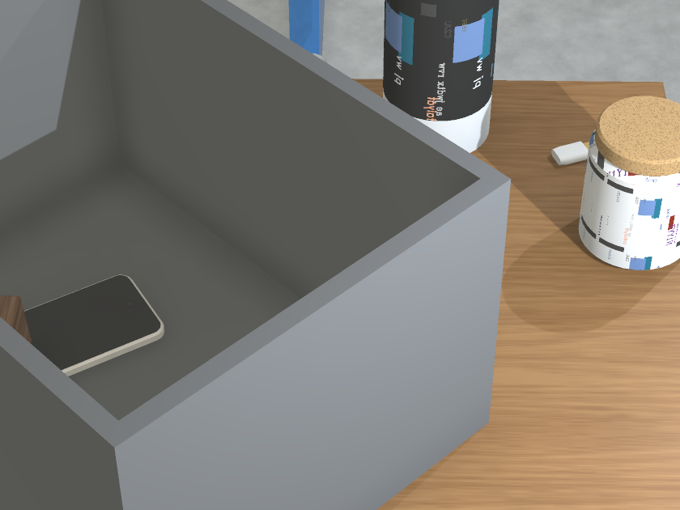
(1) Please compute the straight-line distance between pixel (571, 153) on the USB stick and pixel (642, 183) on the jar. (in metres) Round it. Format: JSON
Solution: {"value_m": 0.16}
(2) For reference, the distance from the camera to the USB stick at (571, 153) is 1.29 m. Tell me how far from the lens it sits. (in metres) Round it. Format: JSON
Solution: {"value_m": 1.29}
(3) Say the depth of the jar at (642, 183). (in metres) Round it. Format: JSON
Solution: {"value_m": 1.15}
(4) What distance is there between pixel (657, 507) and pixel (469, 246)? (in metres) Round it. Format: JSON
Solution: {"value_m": 0.22}
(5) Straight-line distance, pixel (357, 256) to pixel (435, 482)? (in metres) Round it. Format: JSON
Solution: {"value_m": 0.15}
